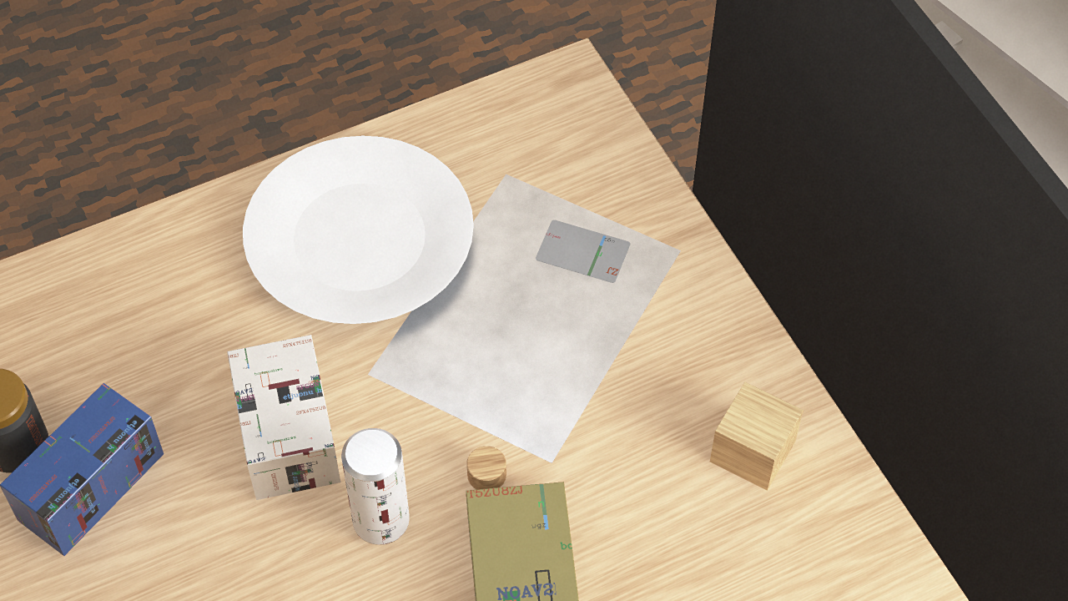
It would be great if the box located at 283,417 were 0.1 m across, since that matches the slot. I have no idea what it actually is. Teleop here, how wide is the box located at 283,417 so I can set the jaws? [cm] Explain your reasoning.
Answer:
Depth ≈ 171.1 cm
Edges: (240, 426), (325, 409)
Apparent span = sqrt((325 - 240)^2 + (426 - 409)^2) = 87 px
Focal length ≈ 1850 px
Actual span = depth * apparent span / focal length = 171.1 * 87 / 1850 = 8.0 cm
